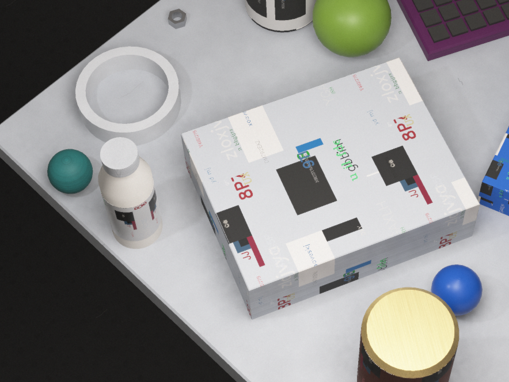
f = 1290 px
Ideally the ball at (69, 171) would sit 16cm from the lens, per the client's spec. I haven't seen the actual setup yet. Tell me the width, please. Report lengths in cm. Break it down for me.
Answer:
Depth ≈ 112.7 cm
Edges: (54, 155), (85, 186)
Span in the image = √((85 - 54)² + (186 - 155)²) = 44 px
Actual span = depth × span in the image / focal length = 112.7 × 44 / 1290 = 3.8 cm
